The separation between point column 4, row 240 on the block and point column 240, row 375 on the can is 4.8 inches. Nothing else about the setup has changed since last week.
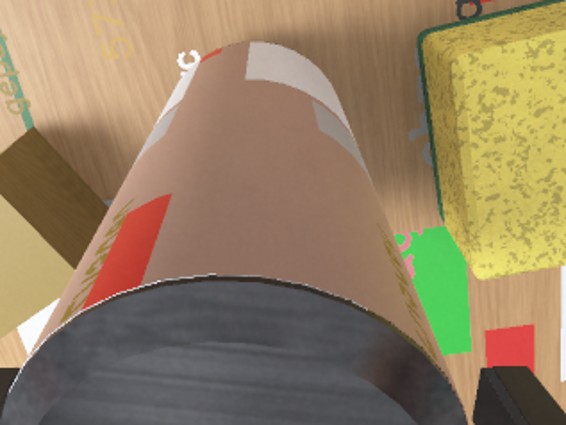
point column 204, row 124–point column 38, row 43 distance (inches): 3.8
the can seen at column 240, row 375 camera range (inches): 2.2
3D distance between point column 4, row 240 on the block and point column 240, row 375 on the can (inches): 4.8
